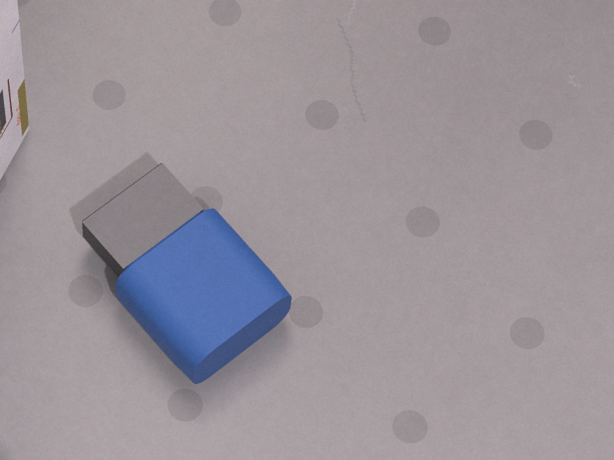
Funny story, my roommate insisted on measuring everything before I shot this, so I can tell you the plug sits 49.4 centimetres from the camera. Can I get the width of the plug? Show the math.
Depth: about 49.4 cm, as given
Edges: (131, 314), (231, 227)
Span in pixels = sqrt((231 - 131)^2 + (314 - 227)^2) = 133 px
Focal length: about 2420 px
Physical span = depth * span in pixels / focal length = 49.4 * 133 / 2420 = 2.7 cm
